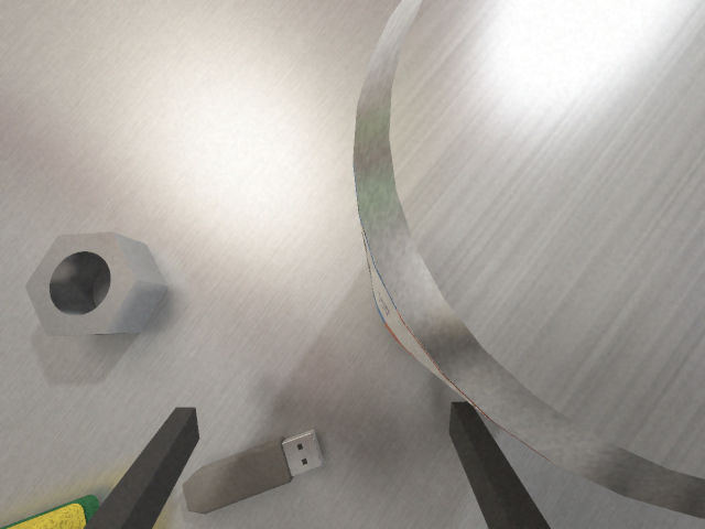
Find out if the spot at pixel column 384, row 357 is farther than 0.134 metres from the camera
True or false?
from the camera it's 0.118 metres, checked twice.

False

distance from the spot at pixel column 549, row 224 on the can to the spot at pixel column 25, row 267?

0.176 metres

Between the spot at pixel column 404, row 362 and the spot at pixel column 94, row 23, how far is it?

0.192 metres

